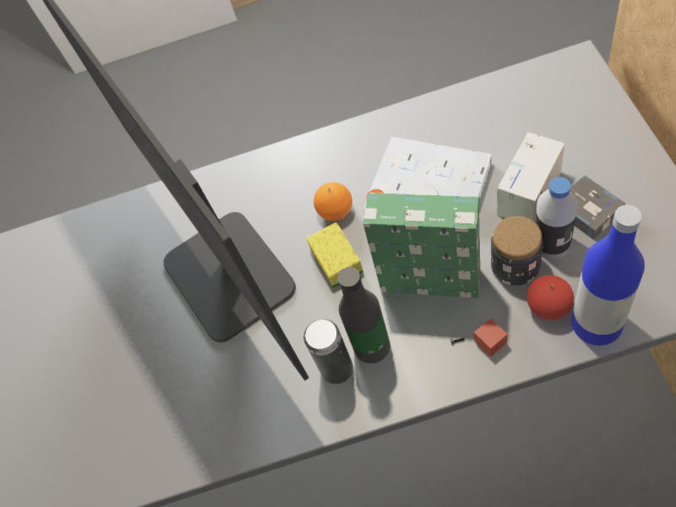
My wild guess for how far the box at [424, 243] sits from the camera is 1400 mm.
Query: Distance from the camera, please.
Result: approx. 1077 mm
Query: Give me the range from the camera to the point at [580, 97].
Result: approx. 1367 mm
